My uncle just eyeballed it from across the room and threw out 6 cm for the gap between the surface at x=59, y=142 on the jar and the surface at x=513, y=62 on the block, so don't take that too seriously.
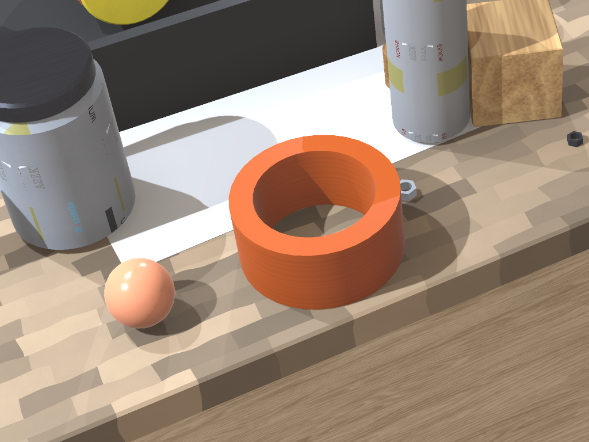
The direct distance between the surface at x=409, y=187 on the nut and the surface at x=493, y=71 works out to 9 cm.
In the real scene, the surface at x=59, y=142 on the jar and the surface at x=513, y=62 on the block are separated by 30 cm, point to point.
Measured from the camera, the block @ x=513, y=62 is 89 cm away.
